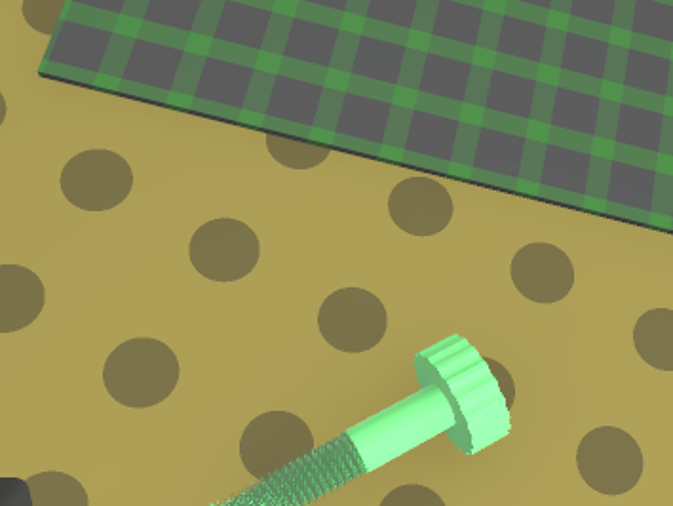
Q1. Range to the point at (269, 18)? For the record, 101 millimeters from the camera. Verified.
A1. 101 millimeters.

